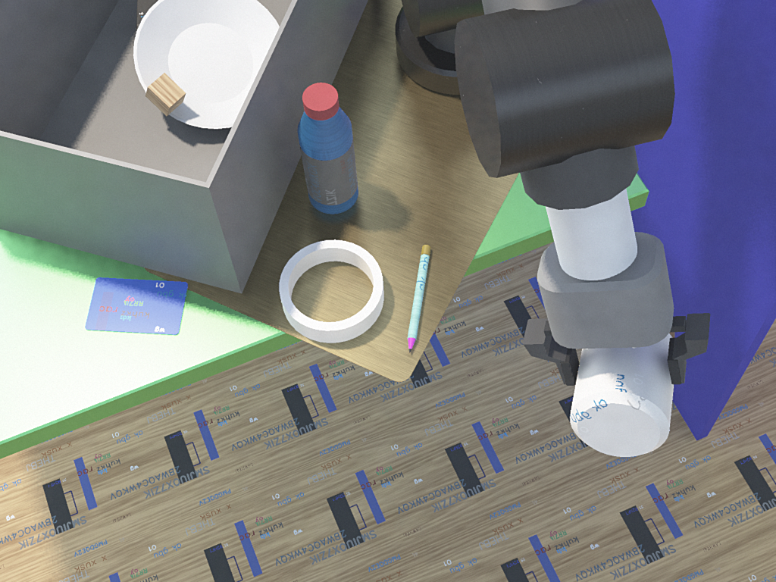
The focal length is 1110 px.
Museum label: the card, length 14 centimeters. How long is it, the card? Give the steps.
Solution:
Physical span ≈ 14.0 cm (given)
Answer: 14.0 cm
